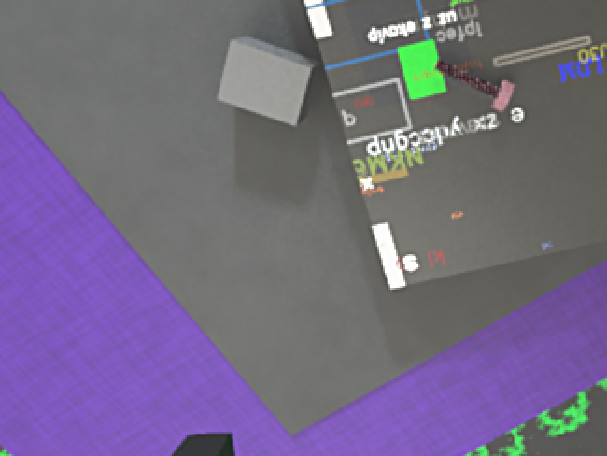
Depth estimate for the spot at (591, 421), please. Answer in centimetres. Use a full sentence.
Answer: Along the camera's viewing axis, the spot at (591, 421) is 141.8 centimeters out.
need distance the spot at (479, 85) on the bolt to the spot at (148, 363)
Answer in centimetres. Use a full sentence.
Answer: As the crow flies, the spot at (479, 85) on the bolt to the spot at (148, 363) is 27.7 centimeters.
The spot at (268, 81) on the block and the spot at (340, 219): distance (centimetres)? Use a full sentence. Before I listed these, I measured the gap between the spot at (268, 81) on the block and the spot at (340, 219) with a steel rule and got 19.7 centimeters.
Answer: The spot at (268, 81) on the block and the spot at (340, 219) are 19.7 centimeters apart.
